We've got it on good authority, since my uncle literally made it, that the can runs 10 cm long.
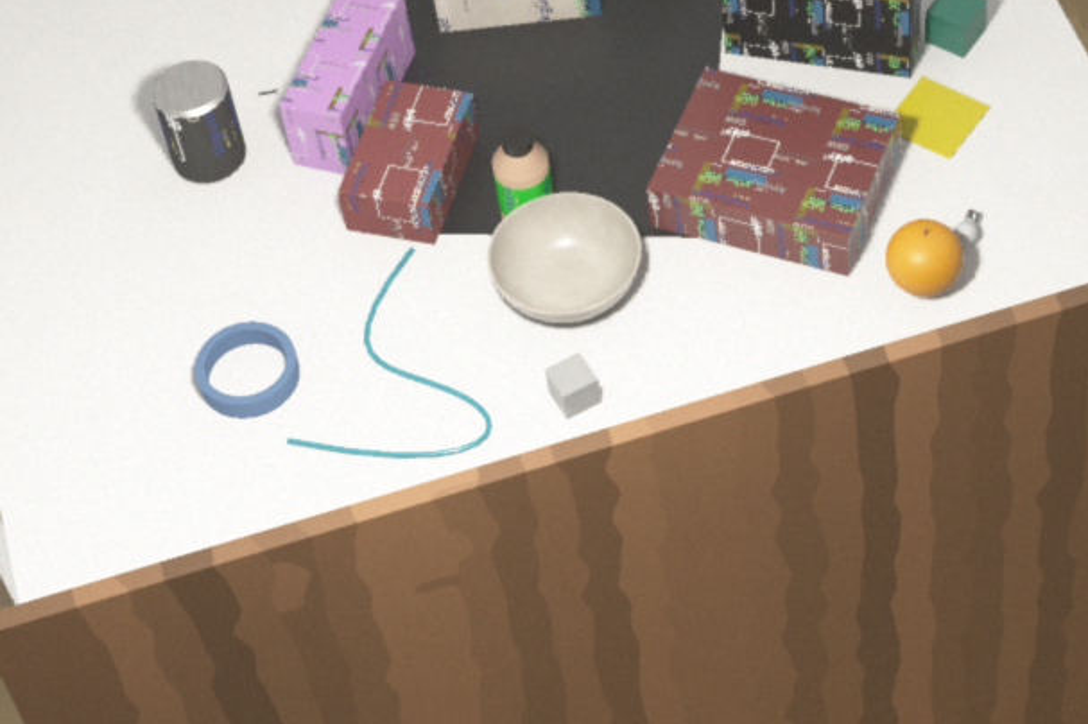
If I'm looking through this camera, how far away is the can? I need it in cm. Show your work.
Real size = 10.0 cm (from the question)
Edge pixels: (181, 62), (218, 179)
Size in pixels = sqrt((218 - 181)**2 + (179 - 62)**2) = 123 px
Focal length ~ 2800 px
Distance from the camera = focal length * real size / size in pixels = 2800 * 10.0 / 123 = 227.6 cm
